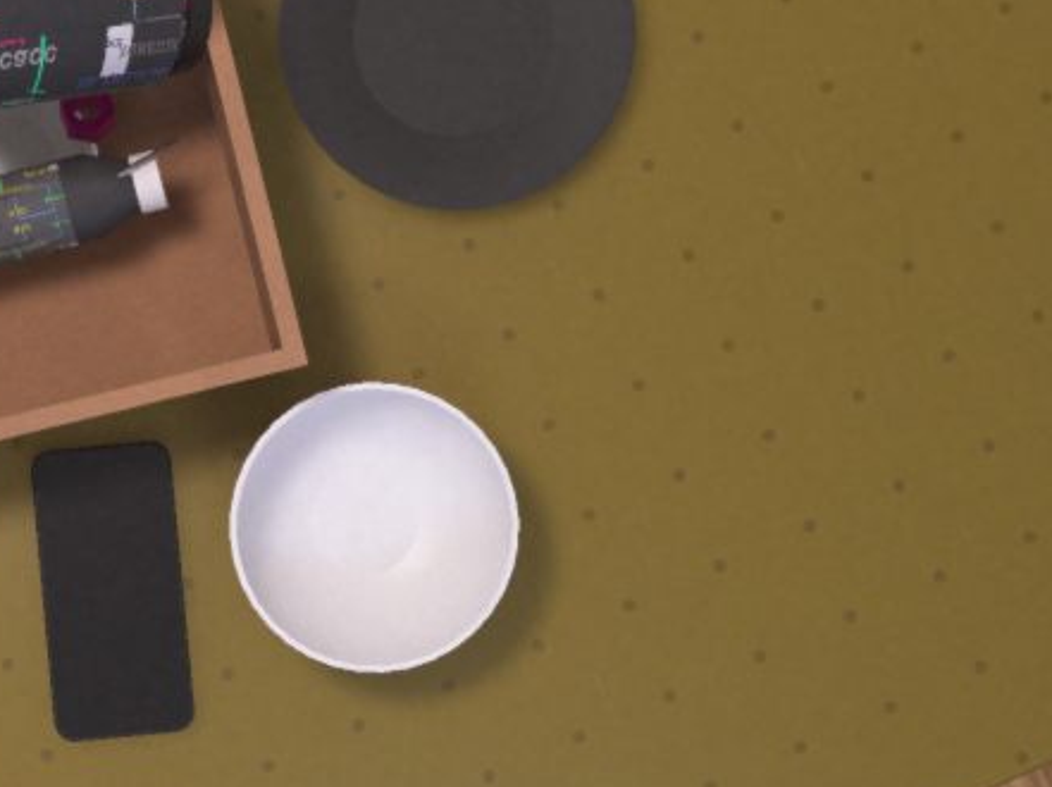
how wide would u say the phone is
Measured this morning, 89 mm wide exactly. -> 89 mm
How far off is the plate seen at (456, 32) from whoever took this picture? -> It's 1556 mm away.
